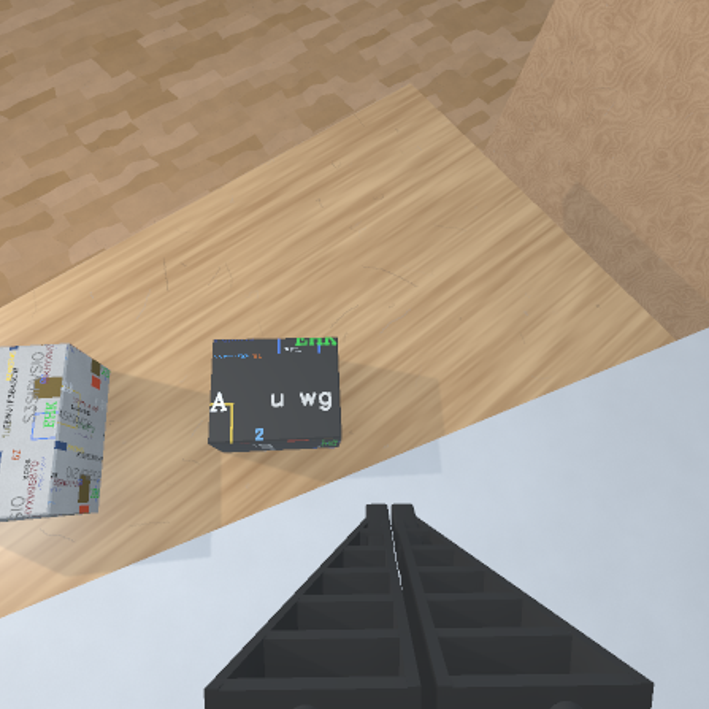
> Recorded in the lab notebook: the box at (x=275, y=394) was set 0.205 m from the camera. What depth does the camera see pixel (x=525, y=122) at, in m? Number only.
0.484
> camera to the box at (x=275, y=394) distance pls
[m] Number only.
0.205
